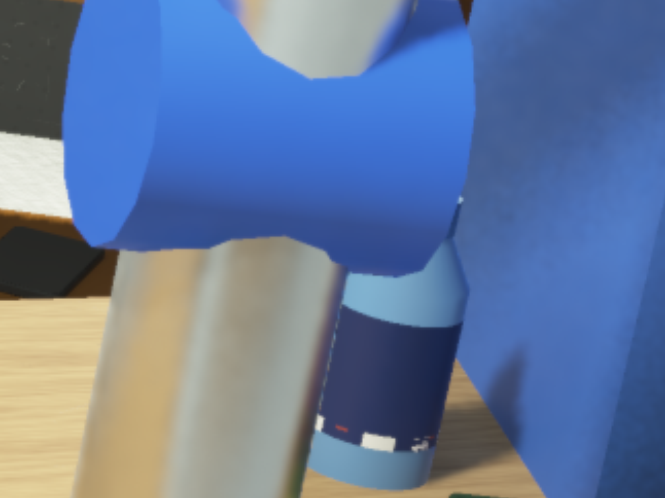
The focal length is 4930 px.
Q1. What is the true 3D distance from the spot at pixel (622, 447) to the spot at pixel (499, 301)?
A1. 0.17 m

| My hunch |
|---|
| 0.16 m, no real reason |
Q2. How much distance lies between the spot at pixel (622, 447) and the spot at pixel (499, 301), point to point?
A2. 0.17 m

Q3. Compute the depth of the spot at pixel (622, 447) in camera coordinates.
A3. 1.75 m

